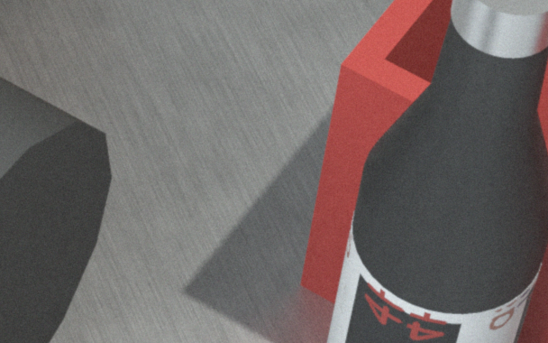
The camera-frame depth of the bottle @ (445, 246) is 705 mm.
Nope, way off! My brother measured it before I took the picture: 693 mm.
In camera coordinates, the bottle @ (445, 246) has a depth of 693 mm.
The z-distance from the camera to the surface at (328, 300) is 853 mm.
